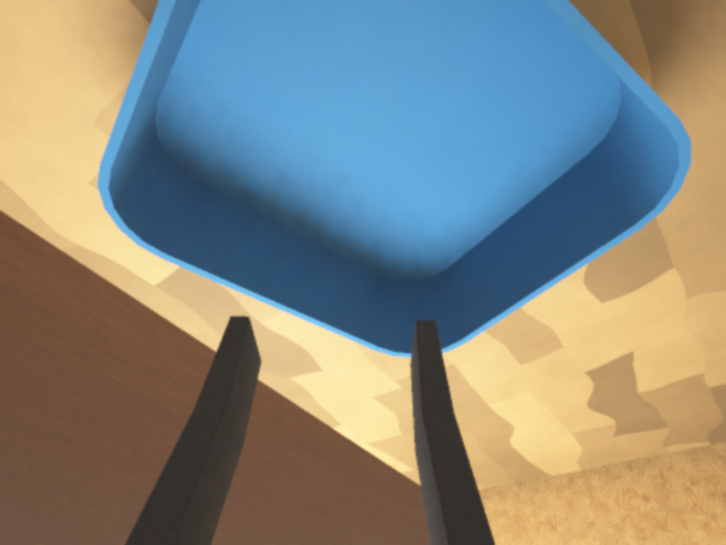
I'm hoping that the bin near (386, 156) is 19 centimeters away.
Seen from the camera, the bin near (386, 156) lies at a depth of 23.4 centimeters.
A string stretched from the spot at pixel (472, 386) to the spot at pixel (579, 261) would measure 22 centimeters.
